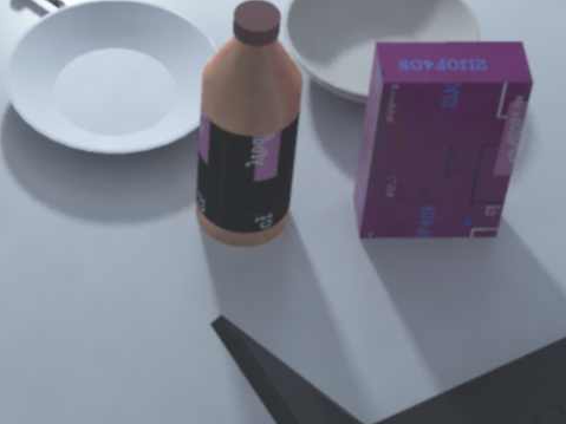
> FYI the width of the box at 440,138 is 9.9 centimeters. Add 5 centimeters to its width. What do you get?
14.9 centimeters
